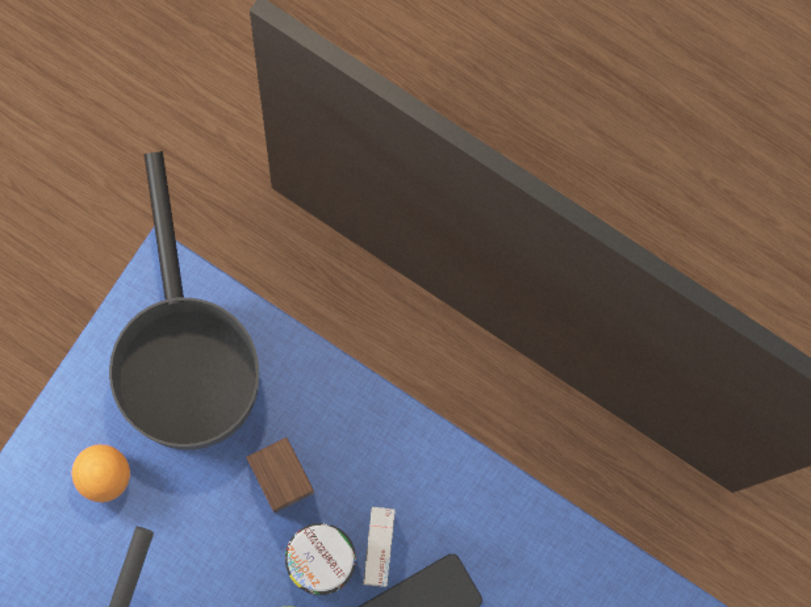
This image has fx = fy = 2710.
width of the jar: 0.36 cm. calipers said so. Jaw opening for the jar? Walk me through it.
0.36 cm can't be right, so I'll go by the picture.
Depth ~ 304.1 cm
Edges: (295, 583), (345, 534)
Size in the image = sqrt((345 - 295)**2 + (583 - 534)**2) = 70 px
Real size = depth * size in the image / focal length = 304.1 * 70 / 2710 = 7.9 cm
